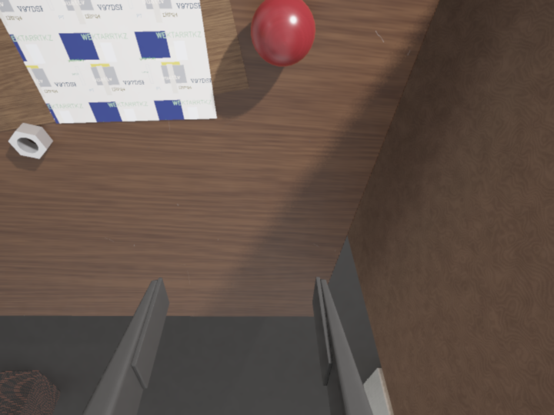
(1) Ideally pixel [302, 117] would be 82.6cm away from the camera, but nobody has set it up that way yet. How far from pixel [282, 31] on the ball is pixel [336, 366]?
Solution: 30.7cm.
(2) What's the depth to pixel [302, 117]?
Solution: 46.1cm.
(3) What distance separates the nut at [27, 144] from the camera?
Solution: 45.7cm.
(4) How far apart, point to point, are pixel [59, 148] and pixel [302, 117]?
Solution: 34.2cm.
